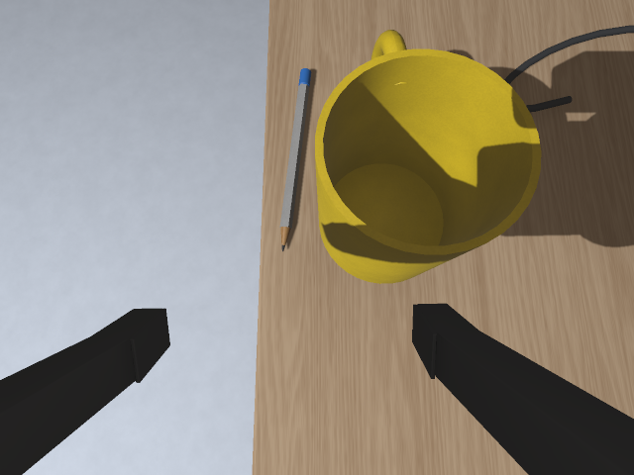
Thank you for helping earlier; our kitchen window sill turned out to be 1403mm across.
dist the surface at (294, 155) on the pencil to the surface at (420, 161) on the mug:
78mm
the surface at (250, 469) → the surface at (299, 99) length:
1069mm
